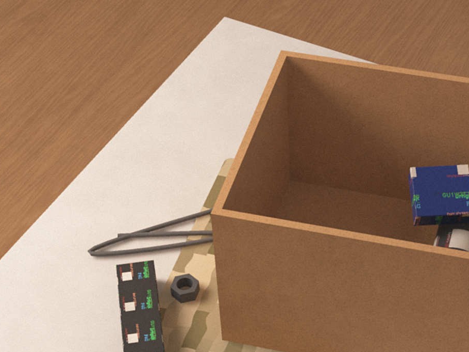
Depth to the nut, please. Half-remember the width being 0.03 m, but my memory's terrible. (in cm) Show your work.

Physical size: about 3.6 cm
Opposite edges: (171, 291), (199, 285)
Apparent size = sqrt((199 - 171)^2 + (291 - 285)^2) = 29 px
Focal length: about 1290 px
Depth = focal length * physical size / apparent size = 1290 * 3.6 / 29 = 160.1 cm
